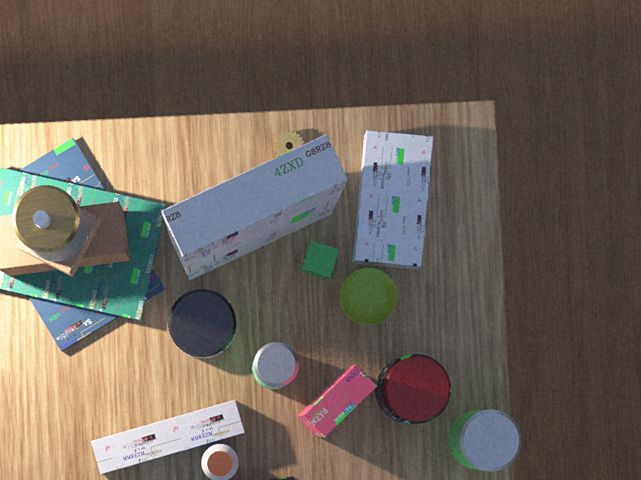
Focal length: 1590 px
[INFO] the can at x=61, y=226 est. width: 0.07 m
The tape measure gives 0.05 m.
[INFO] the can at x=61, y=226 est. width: 0.05 m
